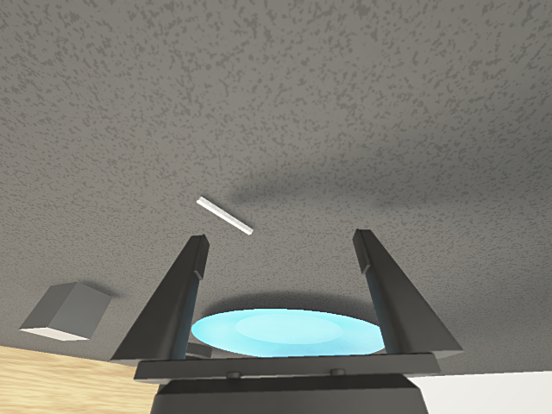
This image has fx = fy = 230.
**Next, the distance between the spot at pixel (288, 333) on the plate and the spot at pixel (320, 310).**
approx. 9.6cm

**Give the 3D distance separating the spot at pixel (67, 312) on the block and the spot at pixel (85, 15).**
approx. 27cm

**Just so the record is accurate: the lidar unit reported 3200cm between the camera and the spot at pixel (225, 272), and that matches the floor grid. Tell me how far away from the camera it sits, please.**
3200cm can't be right. It looks like about 20.6cm.

